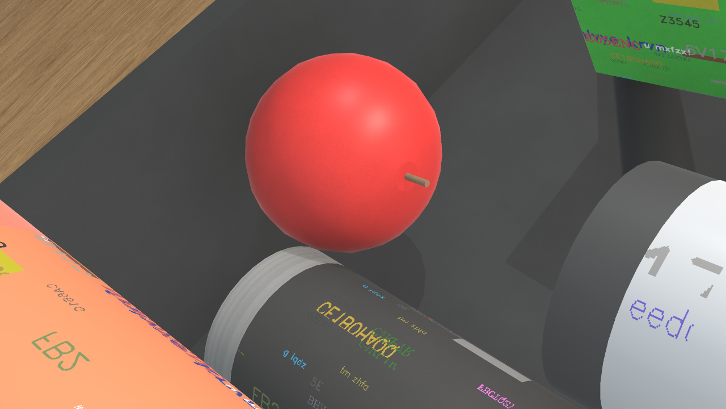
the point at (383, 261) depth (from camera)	13.9 inches
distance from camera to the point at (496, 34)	16.8 inches
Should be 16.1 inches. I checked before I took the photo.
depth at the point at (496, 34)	16.1 inches
